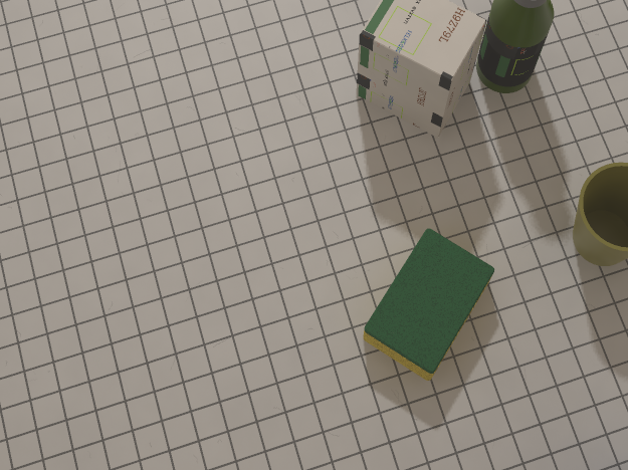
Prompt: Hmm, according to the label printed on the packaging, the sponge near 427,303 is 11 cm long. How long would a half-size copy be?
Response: 5.5 cm

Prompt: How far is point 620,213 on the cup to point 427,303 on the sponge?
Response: 20.3 cm

